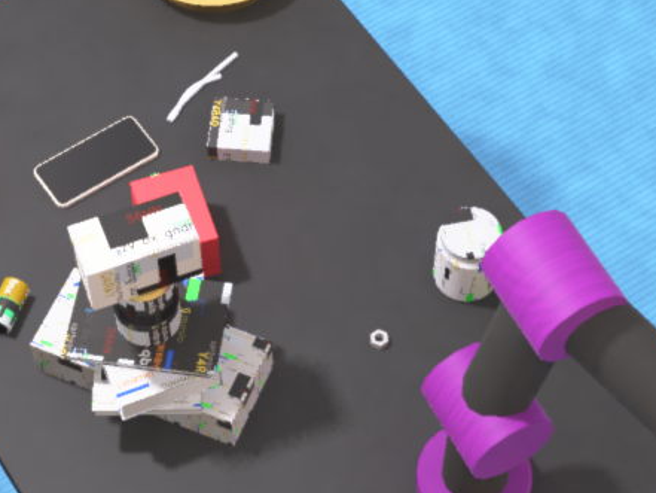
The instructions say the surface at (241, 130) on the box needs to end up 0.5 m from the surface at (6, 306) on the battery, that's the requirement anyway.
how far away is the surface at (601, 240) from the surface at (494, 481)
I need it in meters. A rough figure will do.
about 1.4 m
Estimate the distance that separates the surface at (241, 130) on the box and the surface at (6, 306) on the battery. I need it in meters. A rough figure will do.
about 0.4 m
